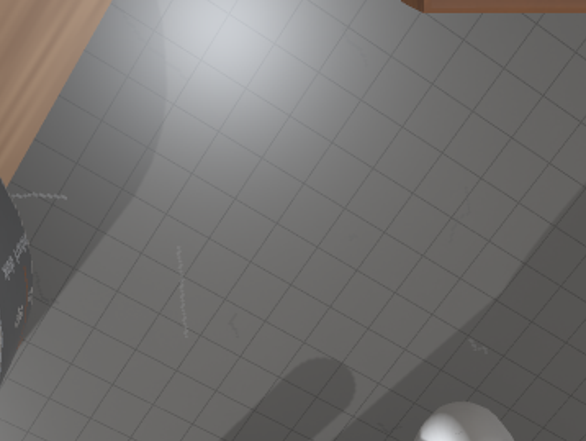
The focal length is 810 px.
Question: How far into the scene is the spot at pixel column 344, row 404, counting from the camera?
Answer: 194 millimetres

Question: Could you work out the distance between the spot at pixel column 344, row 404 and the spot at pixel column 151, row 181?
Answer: 71 millimetres

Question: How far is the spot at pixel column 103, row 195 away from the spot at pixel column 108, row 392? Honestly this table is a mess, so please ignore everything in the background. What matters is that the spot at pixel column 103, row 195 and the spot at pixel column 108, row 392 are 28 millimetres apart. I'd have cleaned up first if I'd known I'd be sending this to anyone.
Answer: 28 millimetres

